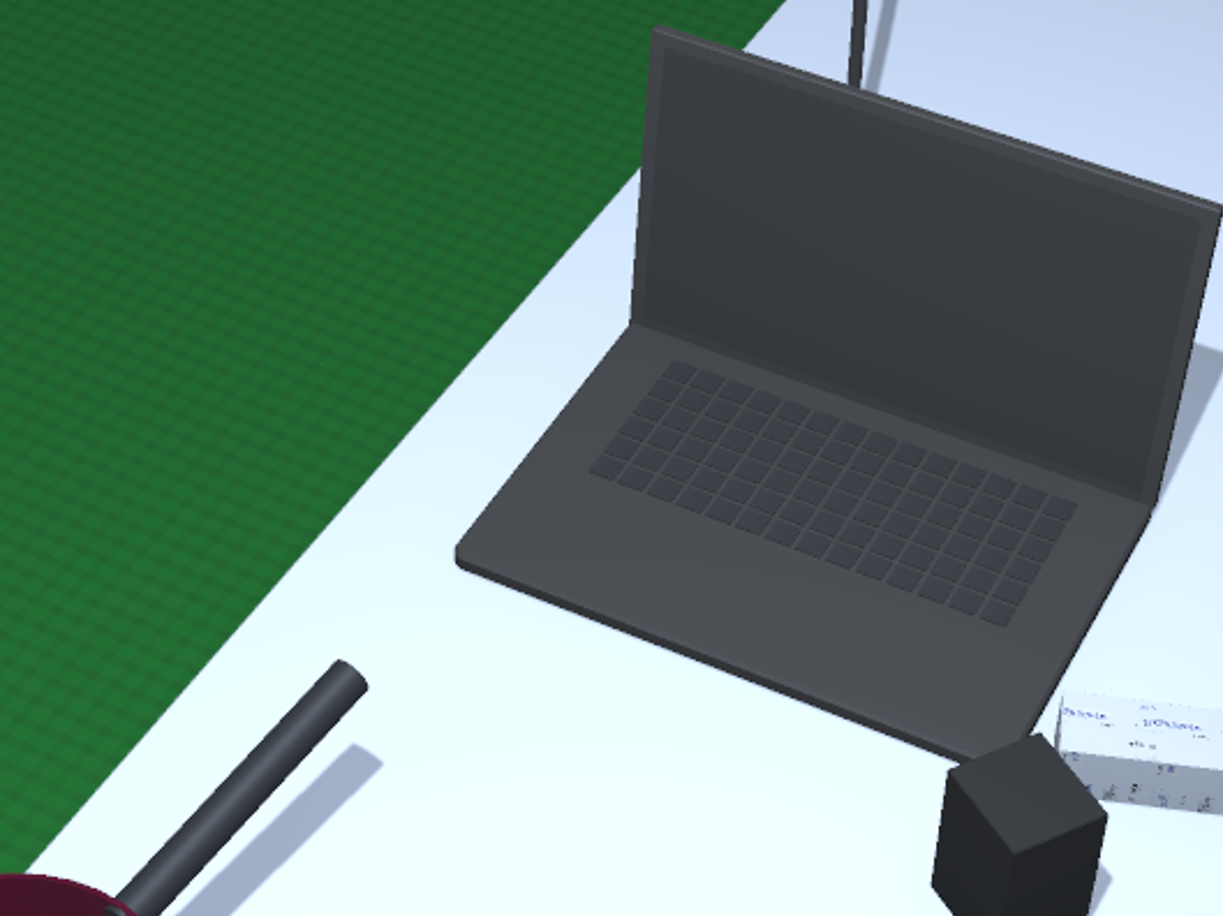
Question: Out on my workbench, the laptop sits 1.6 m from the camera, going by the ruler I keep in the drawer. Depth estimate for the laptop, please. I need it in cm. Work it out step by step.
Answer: Depth = 160.0 cm, as given
Answer: 160.0 cm
